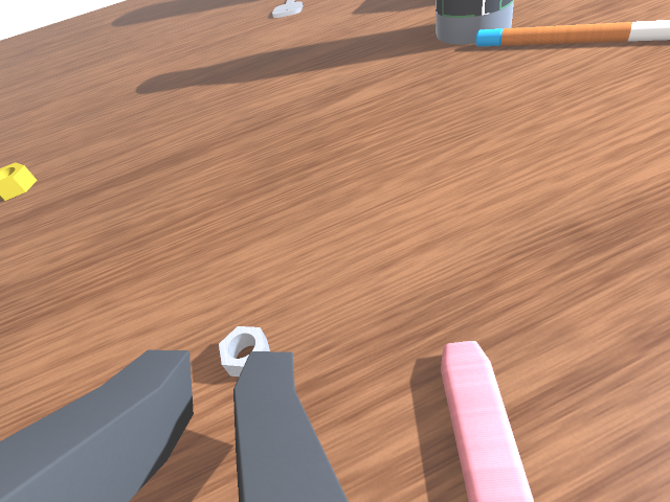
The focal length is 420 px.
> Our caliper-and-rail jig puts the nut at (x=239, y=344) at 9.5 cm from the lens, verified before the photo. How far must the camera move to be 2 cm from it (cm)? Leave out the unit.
7.5
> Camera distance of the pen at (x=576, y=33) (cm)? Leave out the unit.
16.6
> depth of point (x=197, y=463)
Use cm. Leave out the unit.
8
